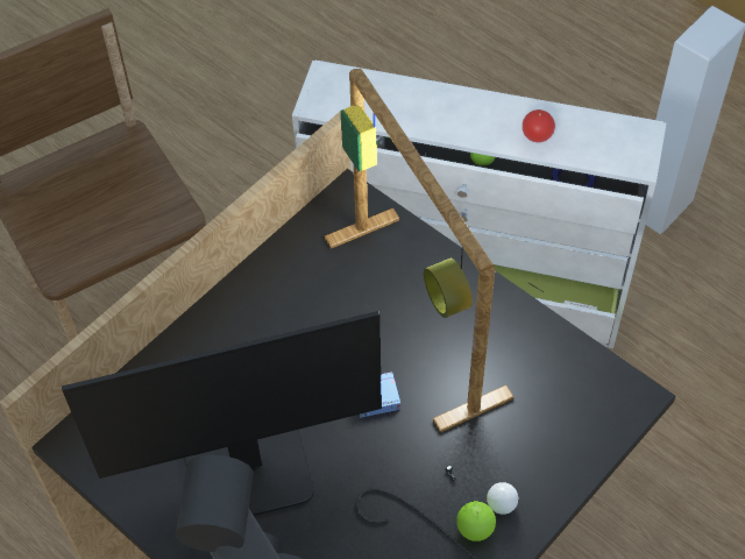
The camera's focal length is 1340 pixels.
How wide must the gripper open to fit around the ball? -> ~0.05 meters.
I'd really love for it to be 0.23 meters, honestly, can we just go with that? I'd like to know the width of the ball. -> ~0.05 meters.
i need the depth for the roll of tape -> ~2.28 meters.
